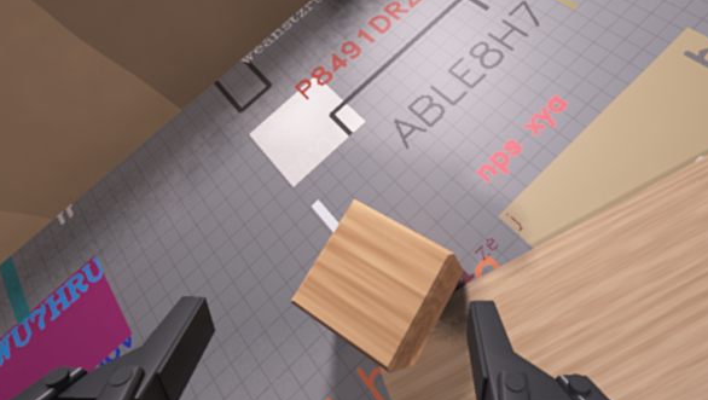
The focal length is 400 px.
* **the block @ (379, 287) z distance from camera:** 141 mm.
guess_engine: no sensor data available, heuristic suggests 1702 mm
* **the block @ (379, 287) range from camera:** 141 mm.
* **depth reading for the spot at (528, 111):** 189 mm.
